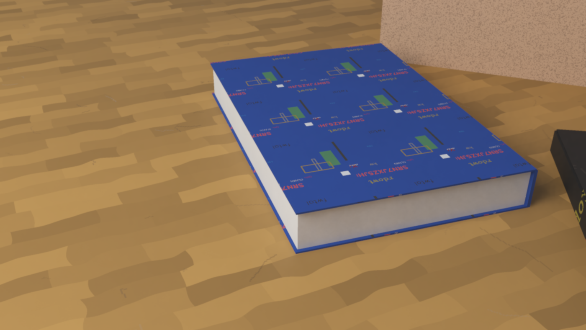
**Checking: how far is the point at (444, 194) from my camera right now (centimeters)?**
33.2 cm

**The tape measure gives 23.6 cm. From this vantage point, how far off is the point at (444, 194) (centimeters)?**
23.6 cm

